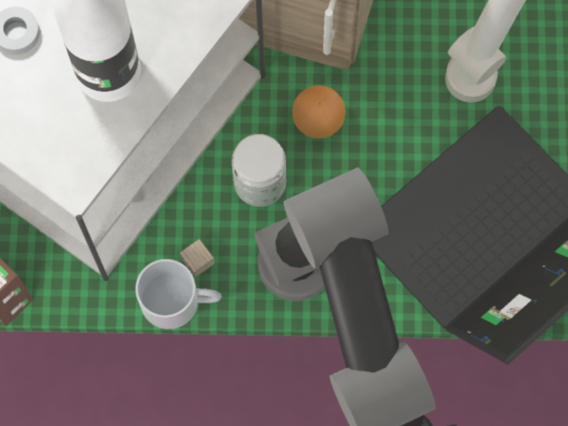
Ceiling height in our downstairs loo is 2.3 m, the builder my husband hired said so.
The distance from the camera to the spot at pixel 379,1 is 2.76 m.
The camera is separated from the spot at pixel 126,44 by 2.21 m.
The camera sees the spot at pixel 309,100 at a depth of 2.64 m.
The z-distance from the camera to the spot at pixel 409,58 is 2.74 m.
